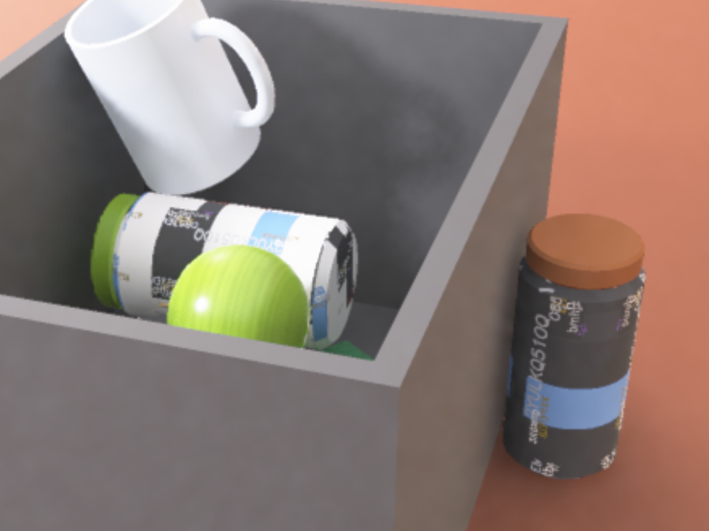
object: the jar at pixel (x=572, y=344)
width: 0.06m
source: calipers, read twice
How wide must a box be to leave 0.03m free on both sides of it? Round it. 0.12m.
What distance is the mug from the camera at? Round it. 0.69m.
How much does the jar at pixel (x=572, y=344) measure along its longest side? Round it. 0.14m.
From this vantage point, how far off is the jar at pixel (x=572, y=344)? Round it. 0.64m.
